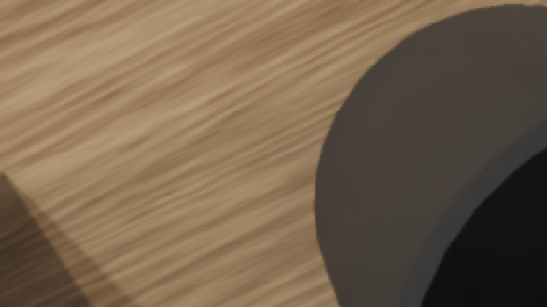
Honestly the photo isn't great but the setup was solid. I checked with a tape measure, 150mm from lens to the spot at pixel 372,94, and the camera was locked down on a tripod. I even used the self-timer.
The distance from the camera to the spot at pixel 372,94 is 150mm.
